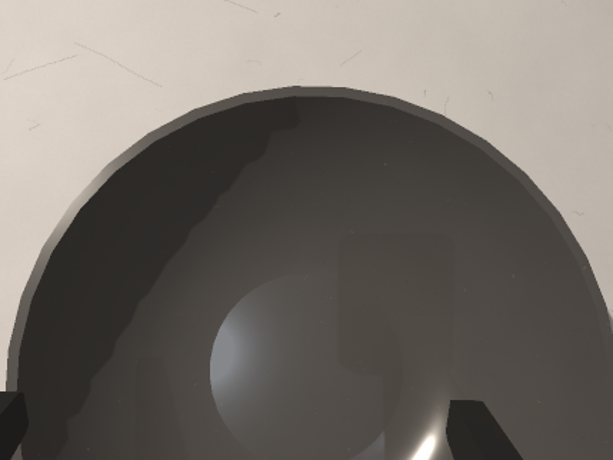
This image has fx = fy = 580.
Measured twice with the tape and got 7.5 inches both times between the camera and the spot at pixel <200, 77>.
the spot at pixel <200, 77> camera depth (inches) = 7.5
